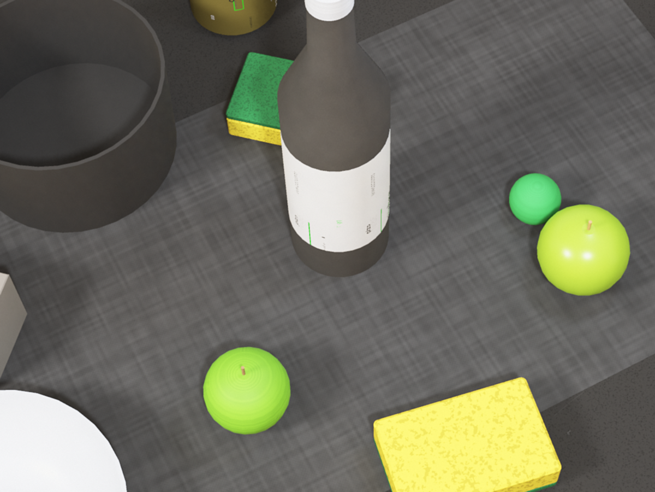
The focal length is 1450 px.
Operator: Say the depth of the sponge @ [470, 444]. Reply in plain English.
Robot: The camera is 1.009 m from the sponge @ [470, 444].
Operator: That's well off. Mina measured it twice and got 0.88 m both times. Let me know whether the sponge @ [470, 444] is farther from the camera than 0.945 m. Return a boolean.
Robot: false
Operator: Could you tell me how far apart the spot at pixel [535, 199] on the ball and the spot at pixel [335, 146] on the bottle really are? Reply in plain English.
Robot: It comes to 0.184 m.
